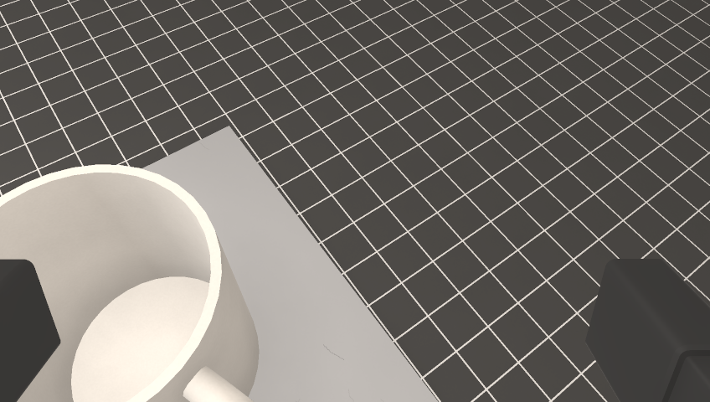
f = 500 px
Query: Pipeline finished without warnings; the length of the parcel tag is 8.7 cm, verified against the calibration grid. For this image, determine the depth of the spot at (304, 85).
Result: approx. 30 cm
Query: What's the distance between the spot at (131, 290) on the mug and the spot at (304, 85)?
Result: approx. 15.1 cm
